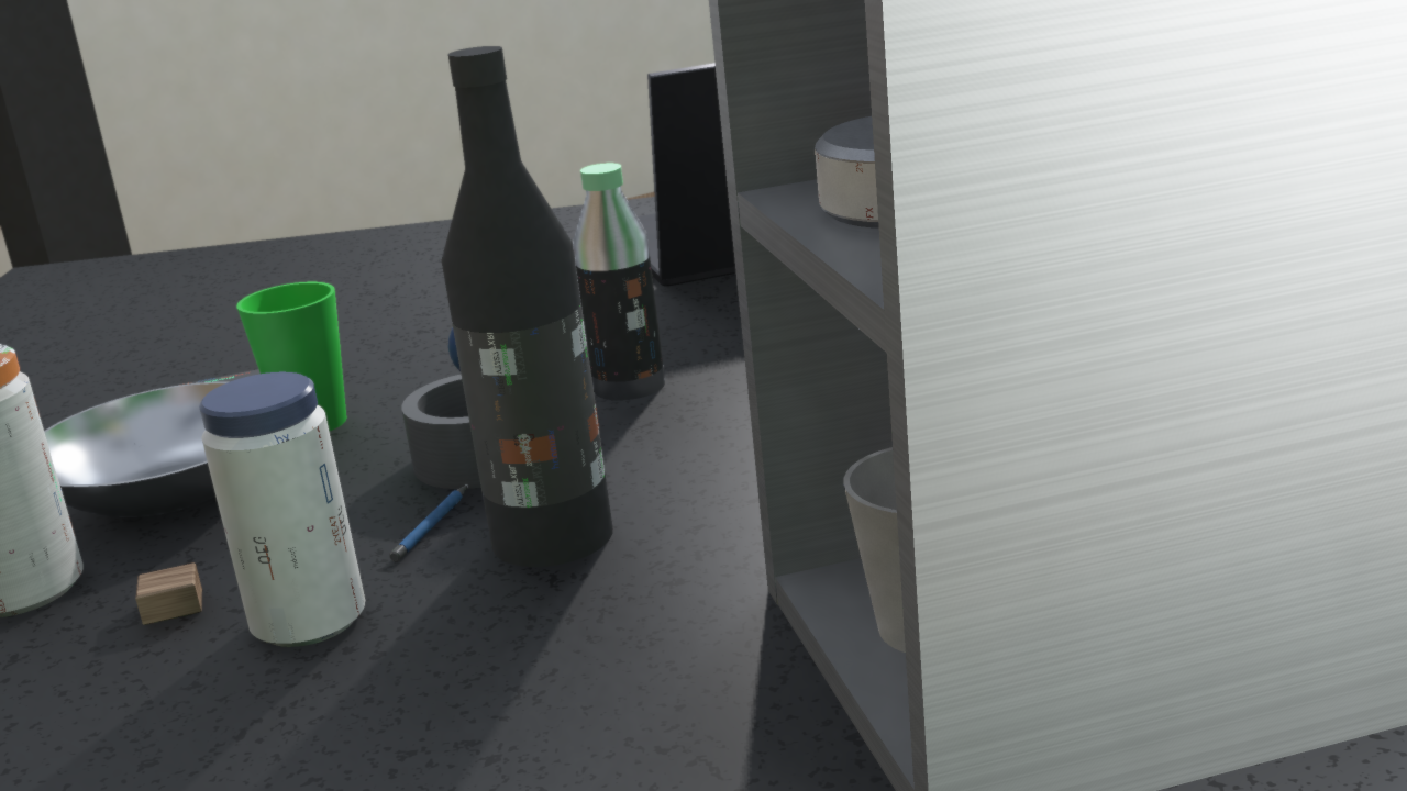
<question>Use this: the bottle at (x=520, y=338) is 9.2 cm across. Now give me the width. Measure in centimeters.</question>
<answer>9.2 centimeters, as you mentioned.</answer>
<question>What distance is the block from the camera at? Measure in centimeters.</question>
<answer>Depth: 108.9 centimeters.</answer>
